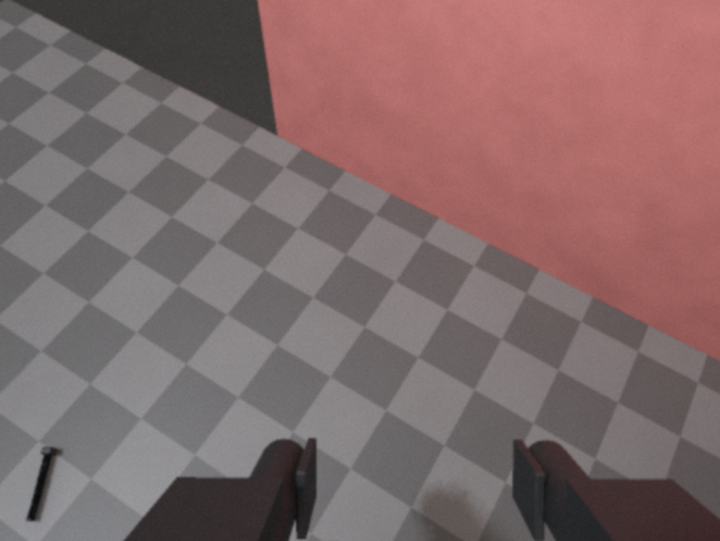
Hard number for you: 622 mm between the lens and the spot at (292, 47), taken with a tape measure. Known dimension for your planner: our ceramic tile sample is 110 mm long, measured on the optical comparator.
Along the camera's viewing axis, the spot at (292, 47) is 622 mm out.
